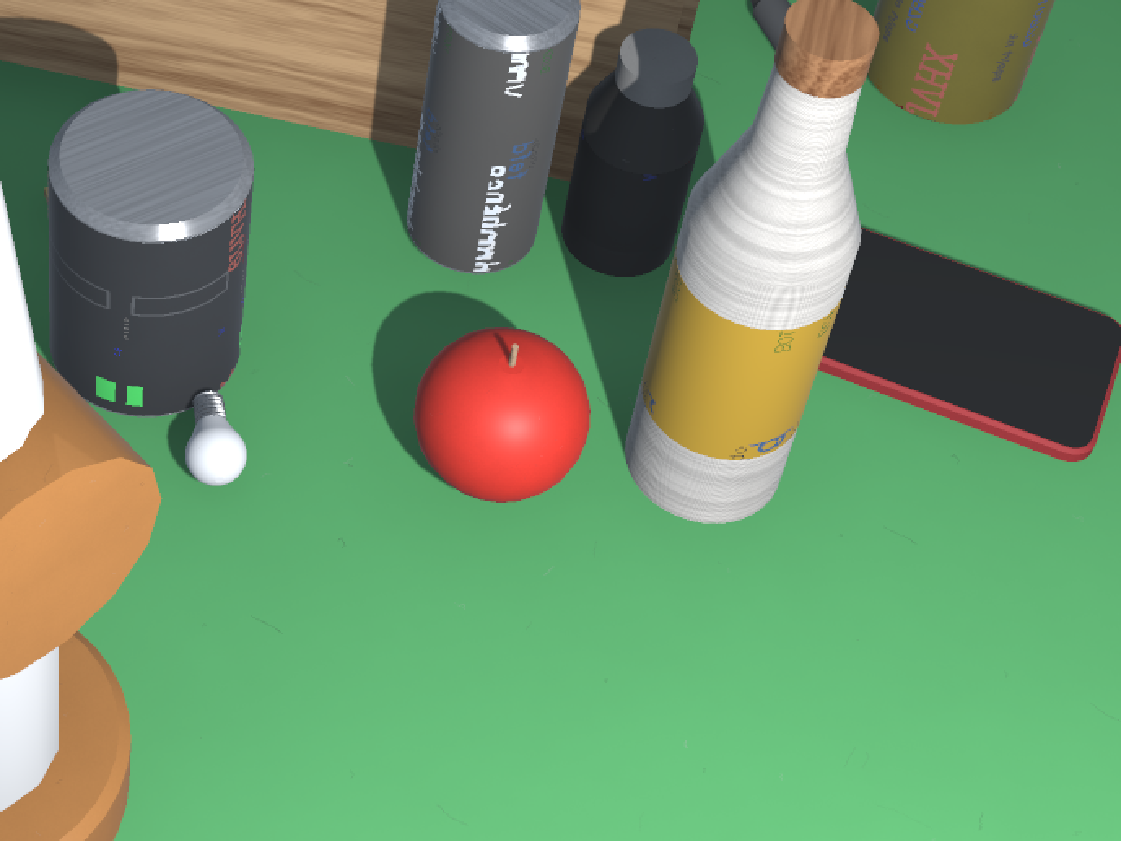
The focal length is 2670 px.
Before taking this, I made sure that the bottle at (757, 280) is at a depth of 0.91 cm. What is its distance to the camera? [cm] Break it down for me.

0.91 cm can't be right, so I'll go by the picture.
Physical size ~ 5.9 cm
Opposite edges: (680, 230), (845, 285)
Size in pixels = sqrt((845 - 680)**2 + (285 - 230)**2) = 174 px
Depth = focal length * physical size / size in pixels = 2670 * 5.9 / 174 = 90.5 cm
